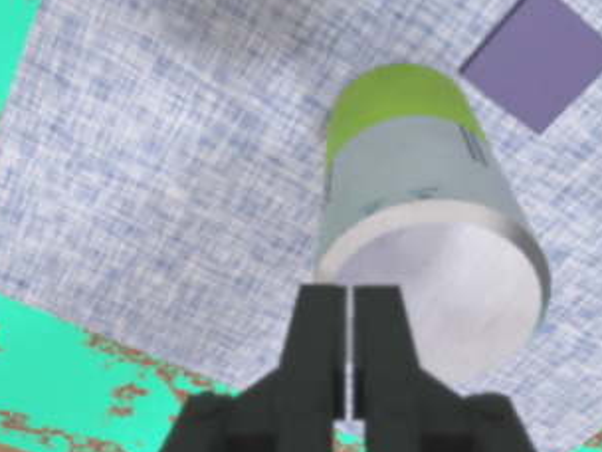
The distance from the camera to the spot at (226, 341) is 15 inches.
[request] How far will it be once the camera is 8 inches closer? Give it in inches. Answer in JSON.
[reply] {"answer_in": 7}
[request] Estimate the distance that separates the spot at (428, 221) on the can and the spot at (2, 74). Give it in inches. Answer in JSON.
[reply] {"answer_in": 9.6}
